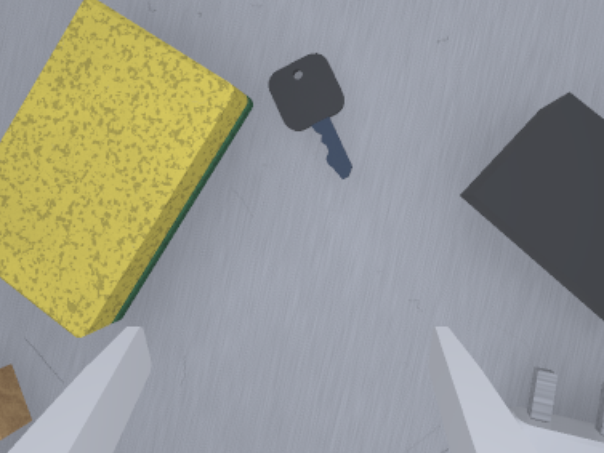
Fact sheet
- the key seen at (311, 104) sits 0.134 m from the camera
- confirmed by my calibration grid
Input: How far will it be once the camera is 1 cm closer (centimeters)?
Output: 12.4 cm.
